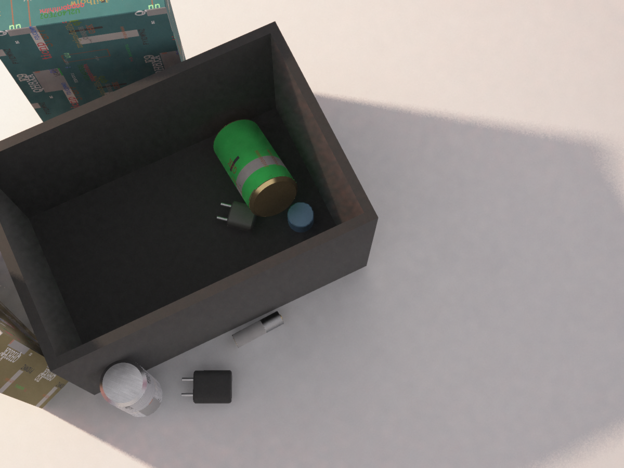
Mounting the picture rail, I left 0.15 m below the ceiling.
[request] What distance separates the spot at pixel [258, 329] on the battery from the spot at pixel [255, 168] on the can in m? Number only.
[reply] 0.2
